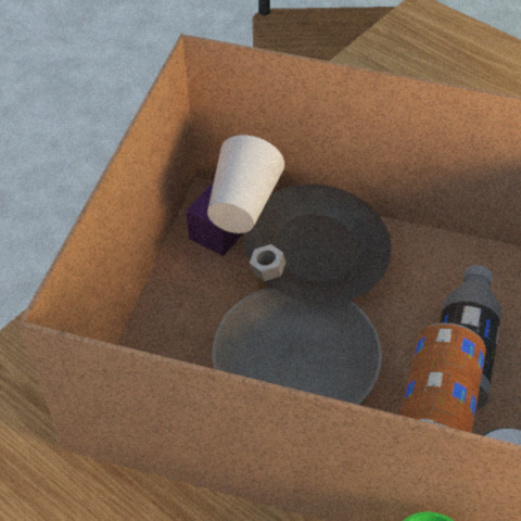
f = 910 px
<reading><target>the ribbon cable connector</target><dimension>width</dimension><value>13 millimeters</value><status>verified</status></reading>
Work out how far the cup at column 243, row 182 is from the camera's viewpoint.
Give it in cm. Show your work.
True size ≈ 6.3 cm
Endpoints: (216, 171), (269, 197)
Size in the image = √((269 − 216)² + (197 − 171)²) = 59 px
Distance from the camera = focal length × true size ÷ size in the image = 910 × 6.3 ÷ 59 = 97.2 cm
